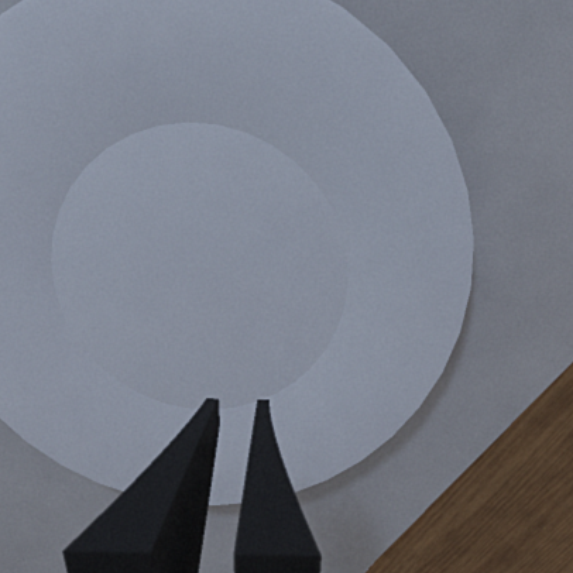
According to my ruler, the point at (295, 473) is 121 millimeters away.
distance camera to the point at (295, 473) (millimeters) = 121
